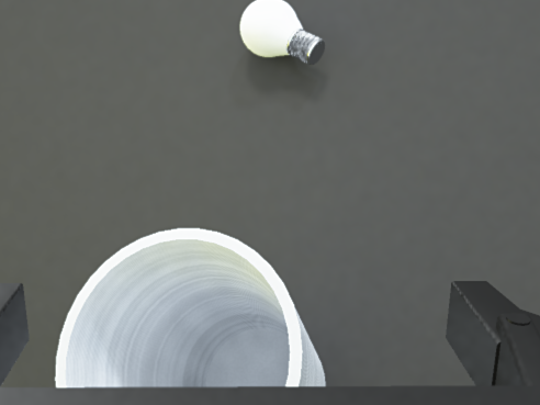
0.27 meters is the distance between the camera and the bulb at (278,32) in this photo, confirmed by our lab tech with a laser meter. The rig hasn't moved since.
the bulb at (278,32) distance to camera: 0.27 meters
